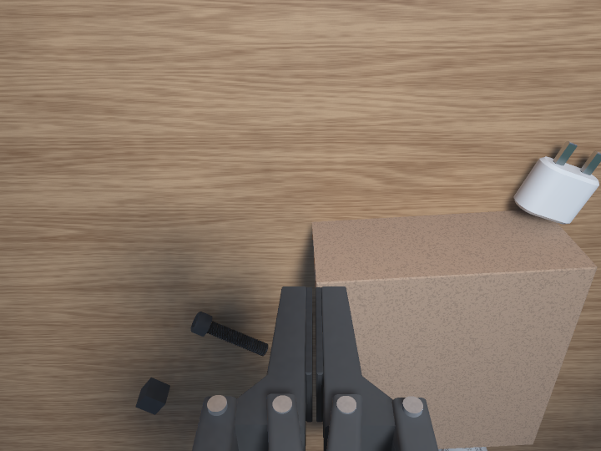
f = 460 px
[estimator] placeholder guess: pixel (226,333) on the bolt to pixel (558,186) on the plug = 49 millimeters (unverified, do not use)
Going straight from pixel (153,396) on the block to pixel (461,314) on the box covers 287 millimeters.
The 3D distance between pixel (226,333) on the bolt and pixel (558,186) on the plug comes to 276 millimeters.
